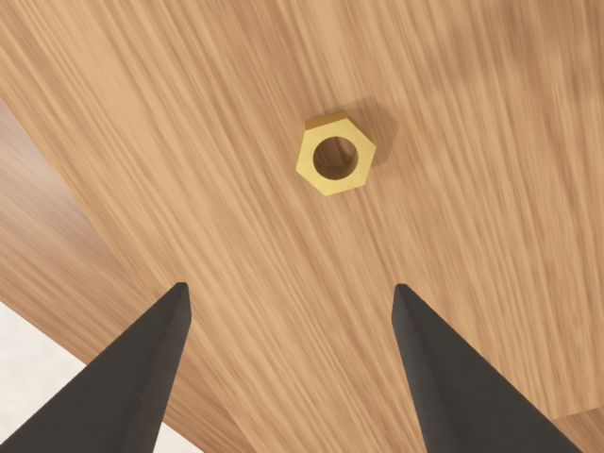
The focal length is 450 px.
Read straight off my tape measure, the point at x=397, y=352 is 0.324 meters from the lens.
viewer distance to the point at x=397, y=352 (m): 0.324
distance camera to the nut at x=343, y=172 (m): 0.248
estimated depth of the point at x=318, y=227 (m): 0.277
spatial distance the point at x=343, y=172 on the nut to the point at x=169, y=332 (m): 0.152
